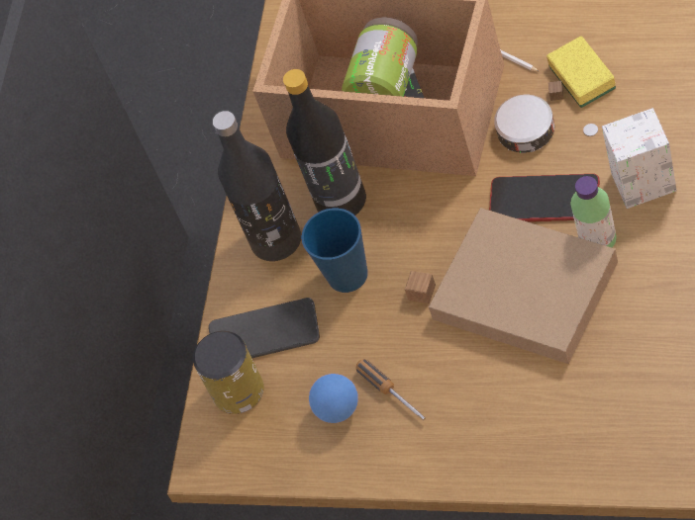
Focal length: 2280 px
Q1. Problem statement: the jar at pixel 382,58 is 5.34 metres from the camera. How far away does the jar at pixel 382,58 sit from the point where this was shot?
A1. 5.34 metres.

